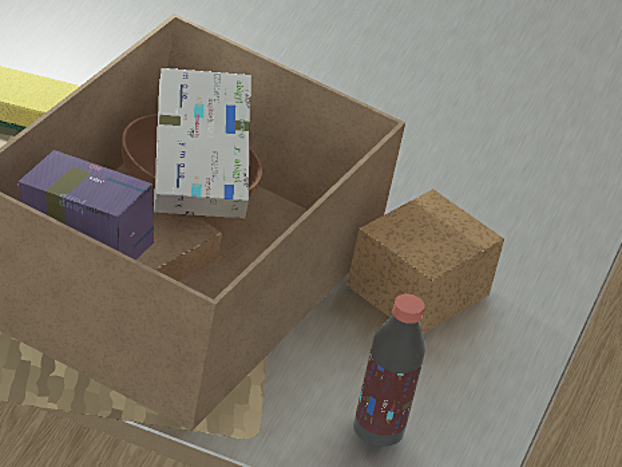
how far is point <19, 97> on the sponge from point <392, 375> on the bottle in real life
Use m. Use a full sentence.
As the crow flies, point <392, 375> on the bottle to point <19, 97> on the sponge is 0.63 metres.
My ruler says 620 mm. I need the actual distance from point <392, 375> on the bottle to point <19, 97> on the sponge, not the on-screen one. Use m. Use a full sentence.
Between point <392, 375> on the bottle and point <19, 97> on the sponge, the distance is 0.62 metres.
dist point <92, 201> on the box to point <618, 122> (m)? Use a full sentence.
Measured point to point, point <92, 201> on the box and point <618, 122> are 0.83 metres apart.
